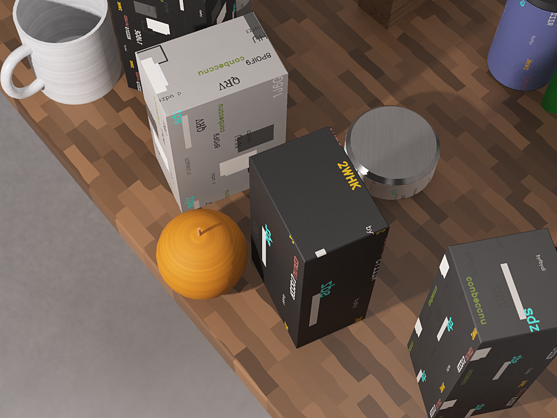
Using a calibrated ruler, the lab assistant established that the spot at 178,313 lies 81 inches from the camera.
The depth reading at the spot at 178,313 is 81 inches.
